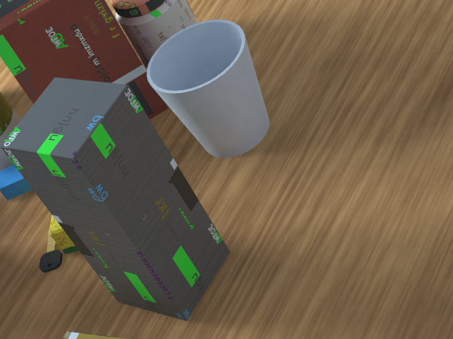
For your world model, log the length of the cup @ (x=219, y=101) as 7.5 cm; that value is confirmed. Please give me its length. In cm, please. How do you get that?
Real span ≈ 7.5 cm (as stated)
No estimate is needed, so the answer is 7.5 cm.
